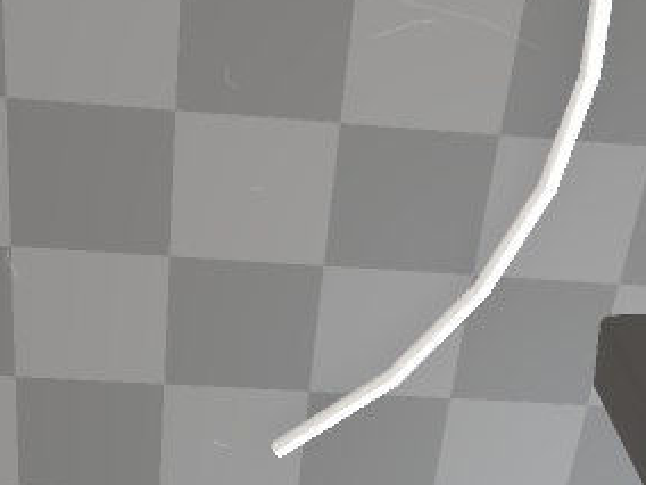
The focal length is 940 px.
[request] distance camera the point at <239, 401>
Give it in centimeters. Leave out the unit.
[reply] 27.7
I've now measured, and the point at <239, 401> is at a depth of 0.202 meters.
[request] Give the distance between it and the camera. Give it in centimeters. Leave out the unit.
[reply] 20.2
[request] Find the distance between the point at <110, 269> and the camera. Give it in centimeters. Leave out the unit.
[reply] 18.5
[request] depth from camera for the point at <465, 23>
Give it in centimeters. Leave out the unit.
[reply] 16.6
